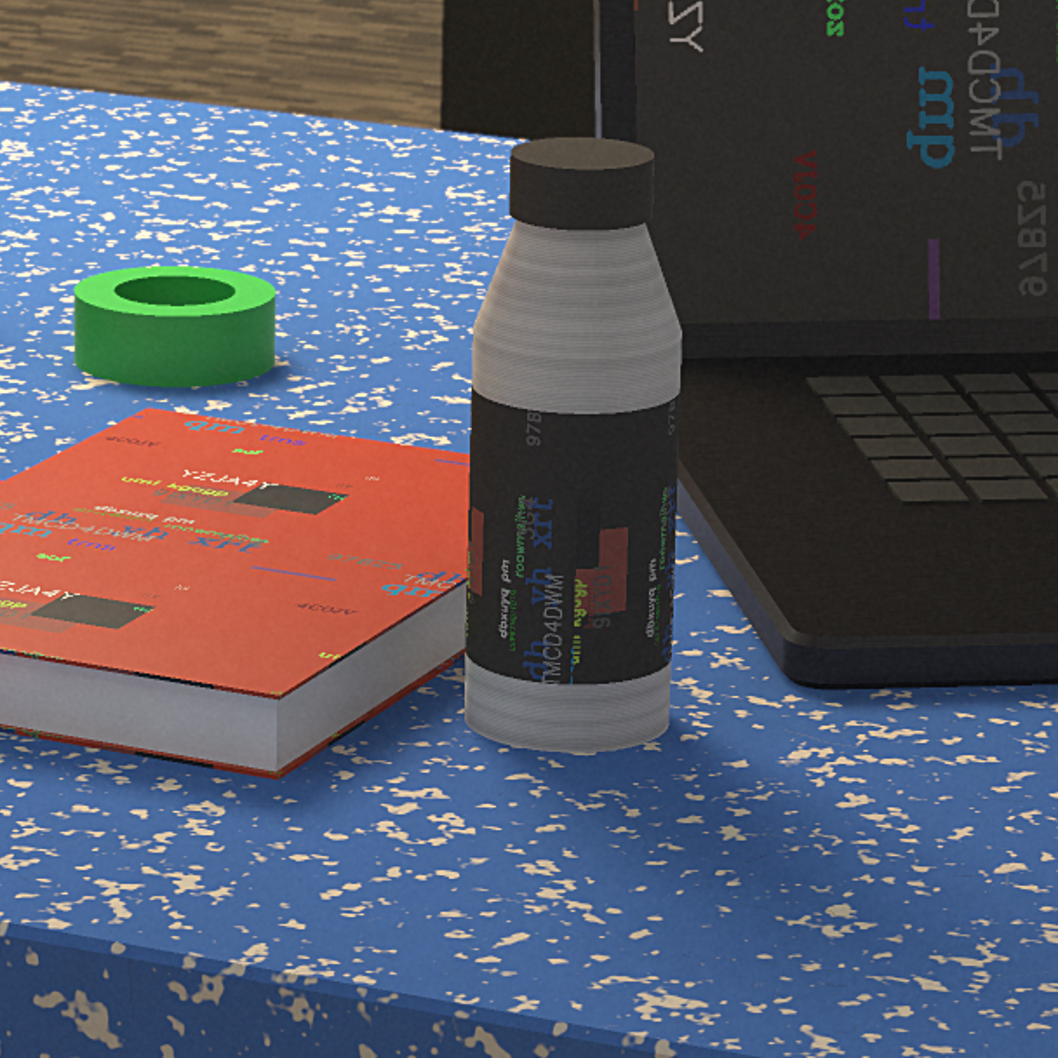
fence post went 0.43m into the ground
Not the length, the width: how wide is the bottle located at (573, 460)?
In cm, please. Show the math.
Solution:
Distance ≈ 121.7 cm
Endpoints: (470, 441), (677, 447)
Size in pixels = √((677 - 470)² + (447 - 441)²) = 207 px
Focal length ≈ 5810 px
Real size = distance × size in pixels / focal length = 121.7 × 207 / 5810 = 4.3 cm
